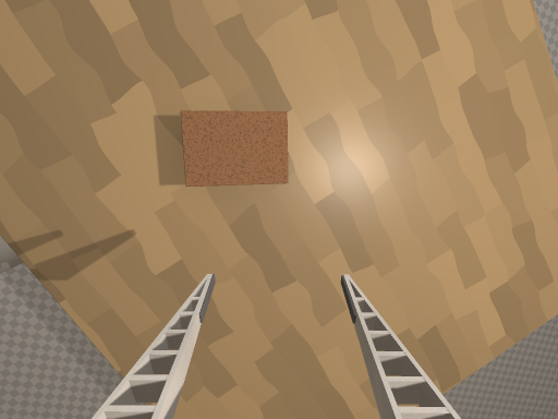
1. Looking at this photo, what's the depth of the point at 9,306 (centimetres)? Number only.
112
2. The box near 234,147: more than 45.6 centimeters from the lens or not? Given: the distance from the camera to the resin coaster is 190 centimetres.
nope
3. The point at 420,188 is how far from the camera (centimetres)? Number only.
47.2
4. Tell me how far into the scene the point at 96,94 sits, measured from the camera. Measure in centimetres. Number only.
37.2
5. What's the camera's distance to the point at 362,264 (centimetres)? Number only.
47.5
